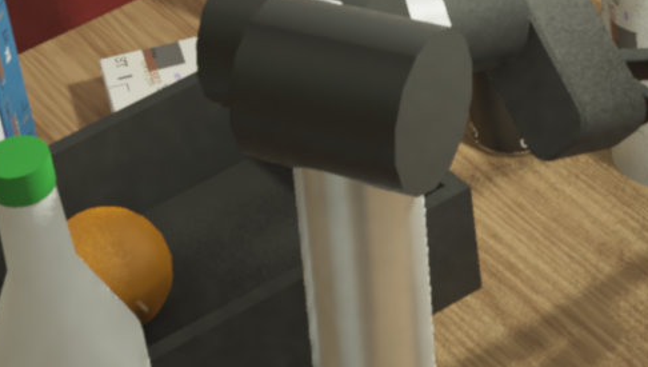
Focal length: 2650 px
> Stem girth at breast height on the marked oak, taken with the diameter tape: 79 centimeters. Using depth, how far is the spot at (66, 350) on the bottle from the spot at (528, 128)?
~24.7 centimeters
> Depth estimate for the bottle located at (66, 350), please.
~120.1 centimeters
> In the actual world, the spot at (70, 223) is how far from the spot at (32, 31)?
~59.1 centimeters
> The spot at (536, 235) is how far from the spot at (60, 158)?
~28.1 centimeters
